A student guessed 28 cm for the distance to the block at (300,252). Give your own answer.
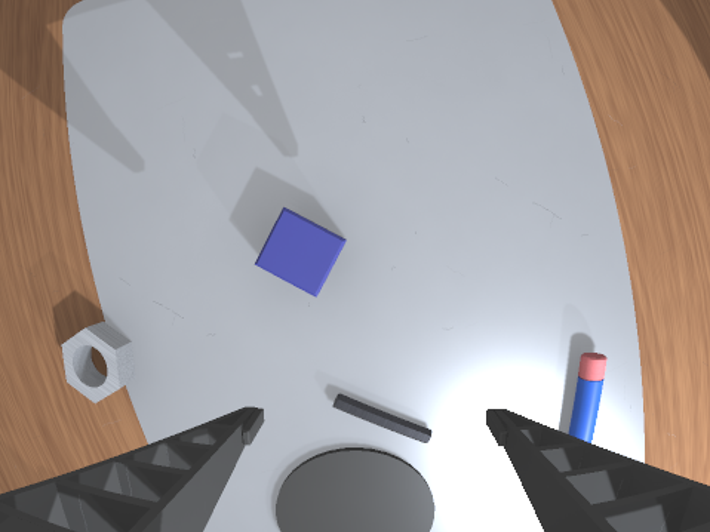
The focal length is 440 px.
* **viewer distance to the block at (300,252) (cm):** 20
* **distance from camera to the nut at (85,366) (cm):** 22
